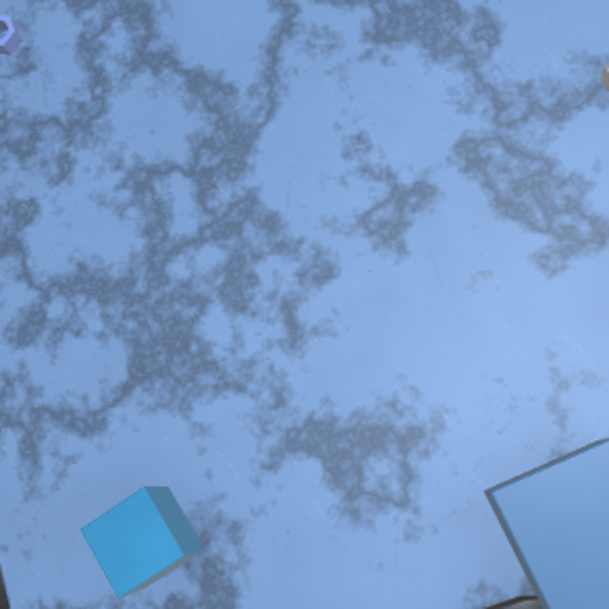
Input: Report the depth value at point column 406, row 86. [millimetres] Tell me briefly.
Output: Close to 436 millimeters.
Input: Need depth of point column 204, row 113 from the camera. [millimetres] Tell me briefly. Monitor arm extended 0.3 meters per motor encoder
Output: Roughly 449 millimeters from the viewpoint.
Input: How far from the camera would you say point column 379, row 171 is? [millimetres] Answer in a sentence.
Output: The camera is 427 millimeters from point column 379, row 171.
